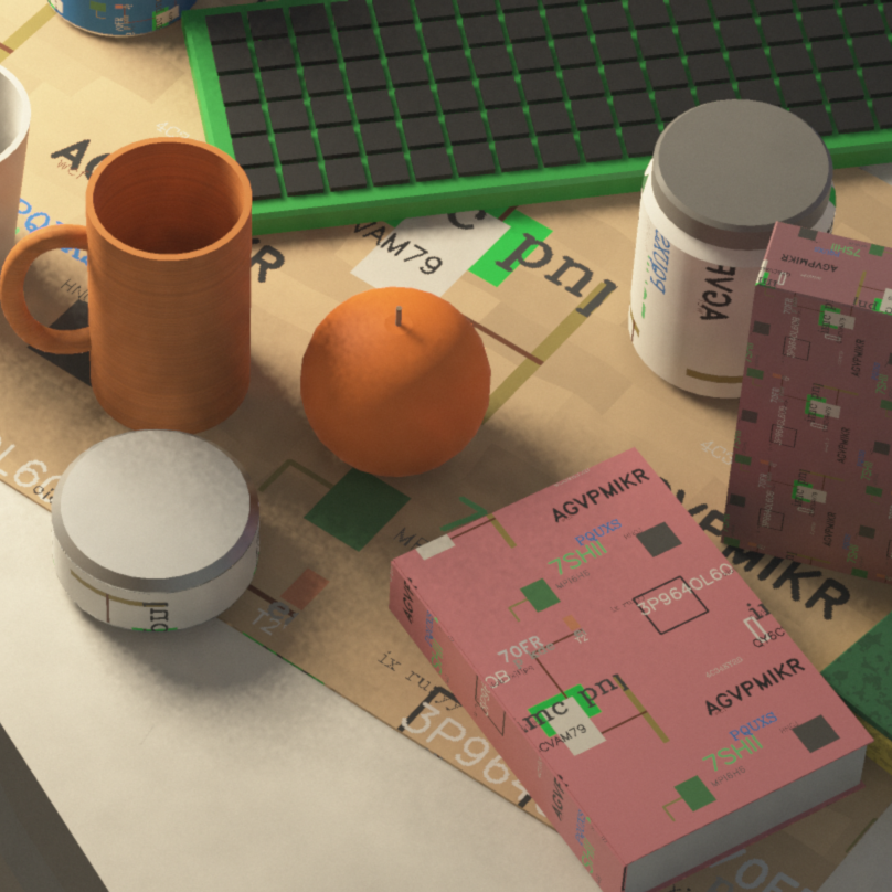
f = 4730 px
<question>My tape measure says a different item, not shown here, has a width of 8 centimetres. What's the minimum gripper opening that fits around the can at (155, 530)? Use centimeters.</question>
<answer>Looks like 8 cm.</answer>
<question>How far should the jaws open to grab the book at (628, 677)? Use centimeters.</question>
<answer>Approximately 12 cm.</answer>
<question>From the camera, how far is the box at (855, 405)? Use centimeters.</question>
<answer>The depth is 187 cm.</answer>
